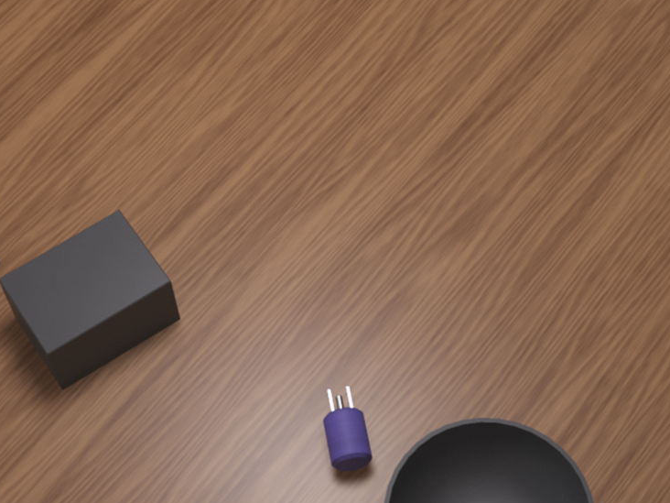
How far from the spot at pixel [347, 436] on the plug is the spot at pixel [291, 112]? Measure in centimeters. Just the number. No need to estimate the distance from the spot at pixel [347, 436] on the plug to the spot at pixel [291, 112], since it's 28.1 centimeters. 28.1
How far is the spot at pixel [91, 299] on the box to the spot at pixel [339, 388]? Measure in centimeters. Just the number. 18
